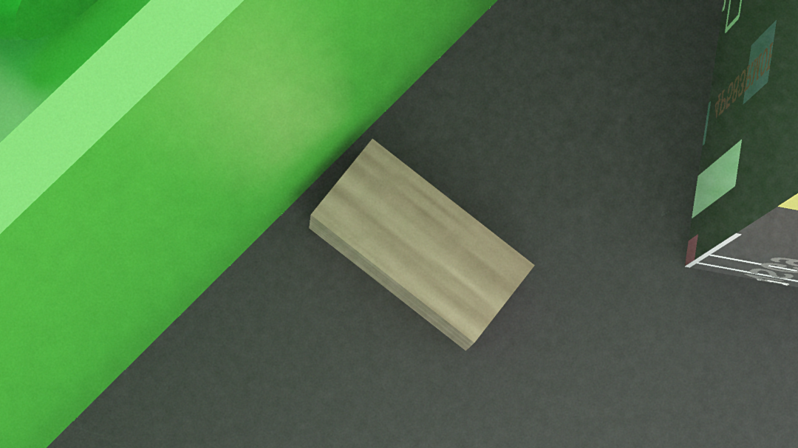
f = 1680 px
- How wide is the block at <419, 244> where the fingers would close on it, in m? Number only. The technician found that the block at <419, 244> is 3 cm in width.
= 0.03
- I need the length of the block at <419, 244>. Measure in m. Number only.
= 0.056
